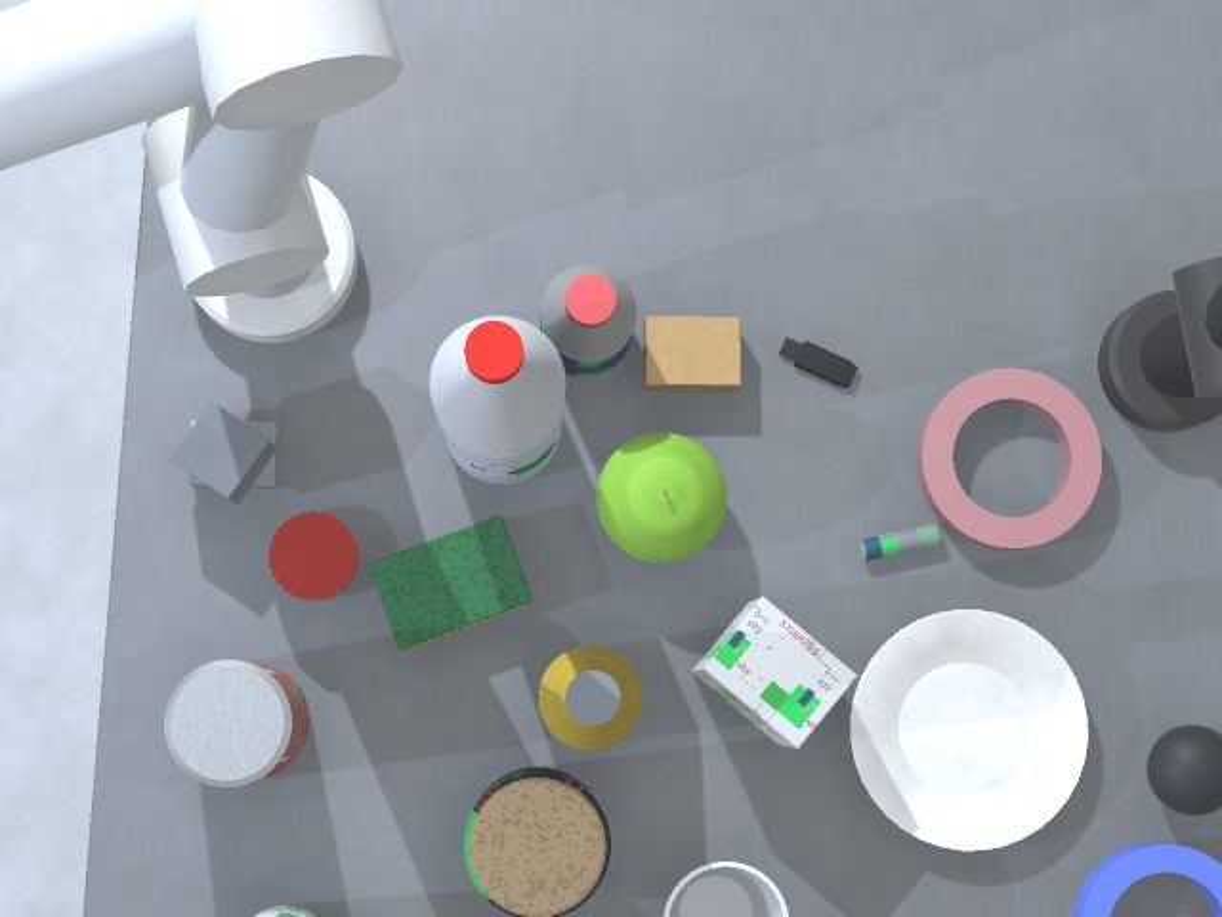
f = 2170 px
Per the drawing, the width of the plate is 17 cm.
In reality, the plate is 17 cm wide.
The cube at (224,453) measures 5 cm across.
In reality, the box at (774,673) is 9 cm wide.
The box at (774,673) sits 146 cm from the camera.
